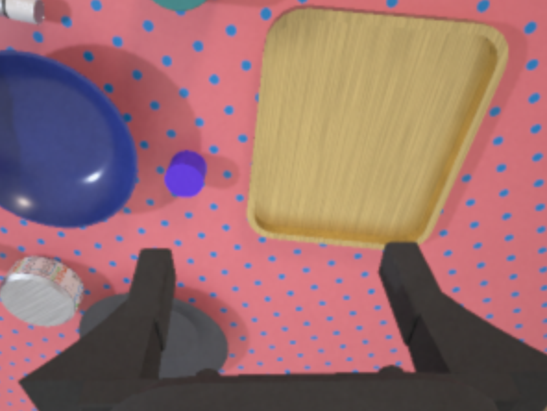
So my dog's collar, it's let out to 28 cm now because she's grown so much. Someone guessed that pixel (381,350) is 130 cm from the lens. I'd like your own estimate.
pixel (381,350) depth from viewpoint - 52.8 cm
